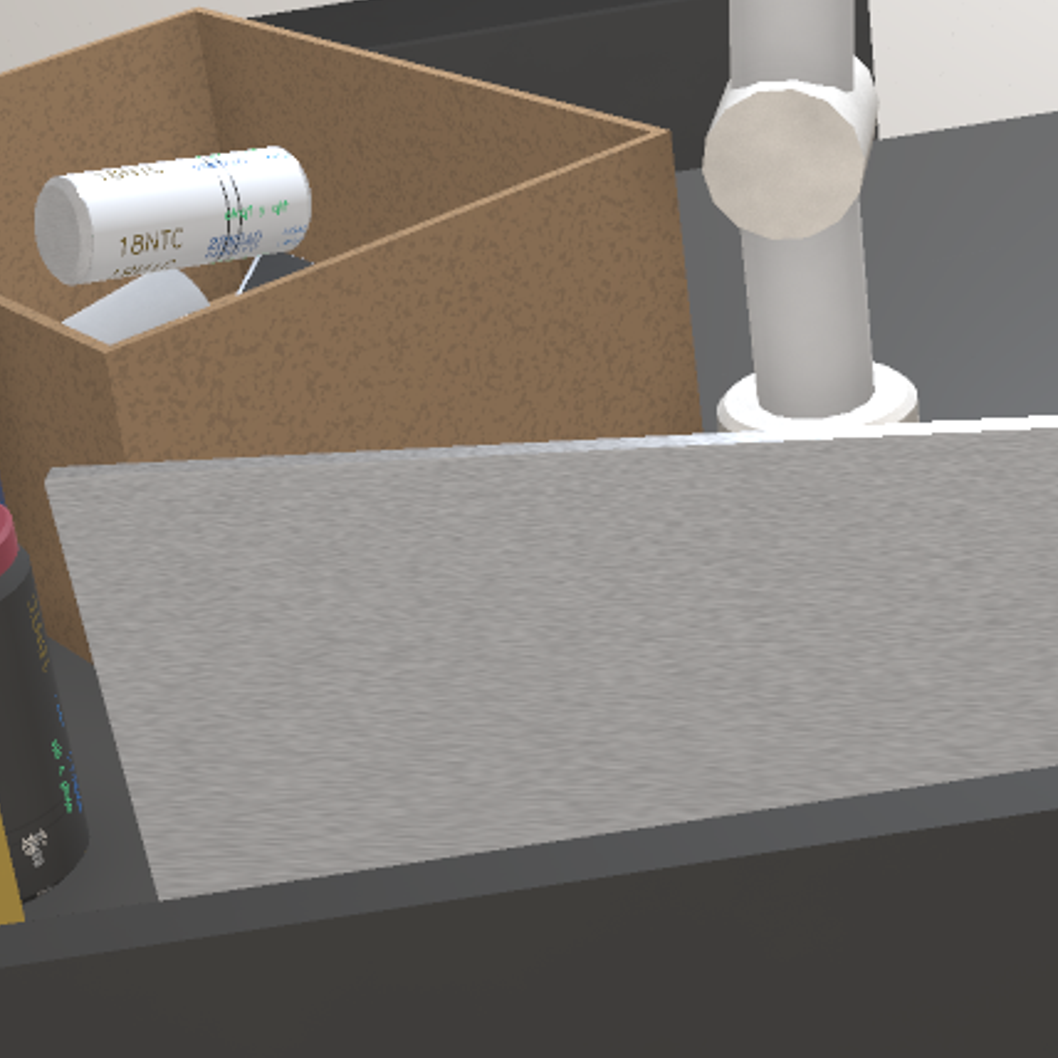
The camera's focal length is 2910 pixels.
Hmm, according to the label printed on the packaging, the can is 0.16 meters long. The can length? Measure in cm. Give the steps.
Actual size ≈ 16.0 cm (from the question)
There's nothing to calculate: the length is 16.0 cm.
